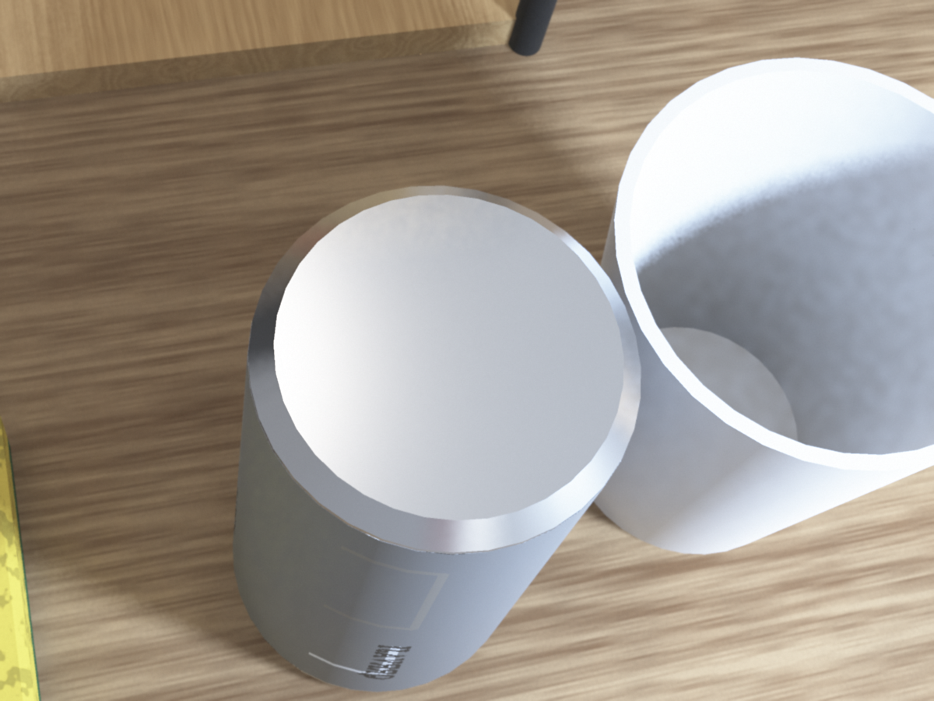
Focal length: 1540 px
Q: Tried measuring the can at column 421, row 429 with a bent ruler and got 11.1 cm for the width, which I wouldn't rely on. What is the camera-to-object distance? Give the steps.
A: Real size: about 6.5 cm
Edge pixels: (242, 425), (622, 455)
Size in pixels = sqrt((622 - 242)^2 + (455 - 425)^2) = 381 px
Distance = focal length * real size / size in pixels = 1540 * 6.5 / 381 = 26.3 cm
